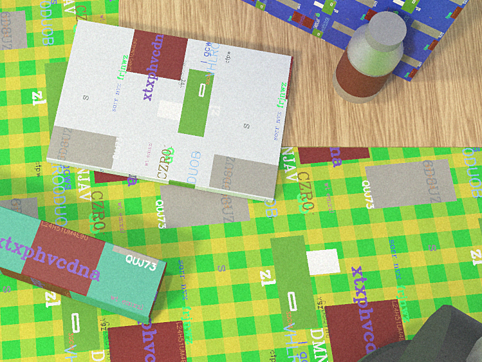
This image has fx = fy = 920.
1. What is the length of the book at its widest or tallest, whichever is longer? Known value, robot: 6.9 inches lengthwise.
6.9 inches.
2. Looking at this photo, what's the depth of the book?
28.4 inches.
